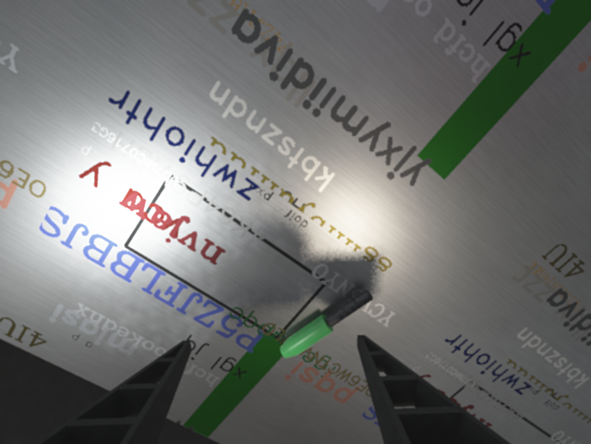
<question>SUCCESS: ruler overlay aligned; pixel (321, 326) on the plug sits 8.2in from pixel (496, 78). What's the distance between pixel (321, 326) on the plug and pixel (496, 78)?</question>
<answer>No need to estimate: it's 8.2in.</answer>
